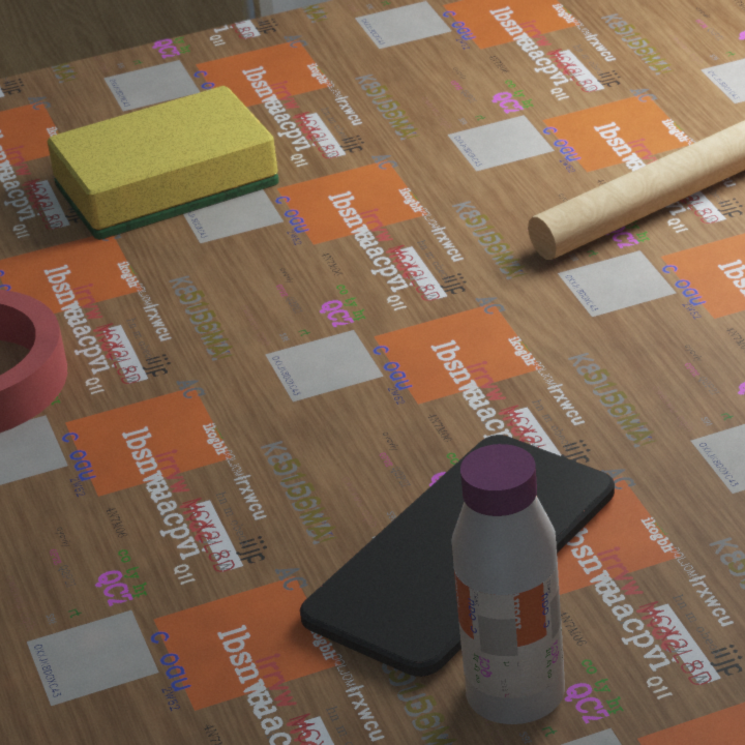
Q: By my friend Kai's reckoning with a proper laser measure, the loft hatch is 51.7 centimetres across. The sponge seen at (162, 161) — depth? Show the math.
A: Actual size ~ 12.0 cm
Opposite edges: (61, 192), (267, 131)
Size in pixels = sqrt((267 - 61)**2 + (192 - 131)**2) = 215 px
Focal length ~ 2490 px
Depth = focal length * actual size / size in pixels = 2490 * 12.0 / 215 = 139.0 cm
